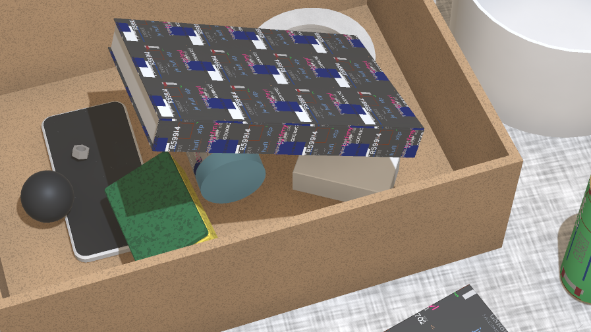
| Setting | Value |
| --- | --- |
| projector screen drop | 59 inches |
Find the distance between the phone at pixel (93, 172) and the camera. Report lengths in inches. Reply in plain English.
The z-distance from the camera to the phone at pixel (93, 172) is 42.4 inches.

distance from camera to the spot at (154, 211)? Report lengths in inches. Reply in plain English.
The depth of the spot at (154, 211) is 39.3 inches.

